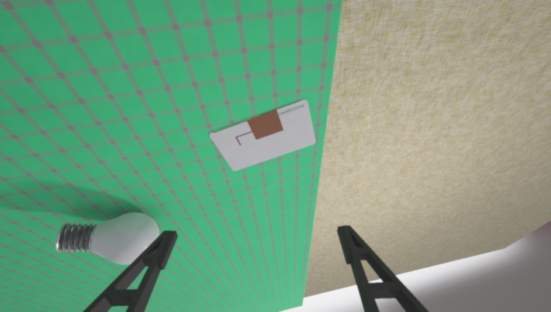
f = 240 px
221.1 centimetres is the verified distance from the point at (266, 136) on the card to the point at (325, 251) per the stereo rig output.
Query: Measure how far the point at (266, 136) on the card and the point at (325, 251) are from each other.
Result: You said it's 221.1 centimetres.
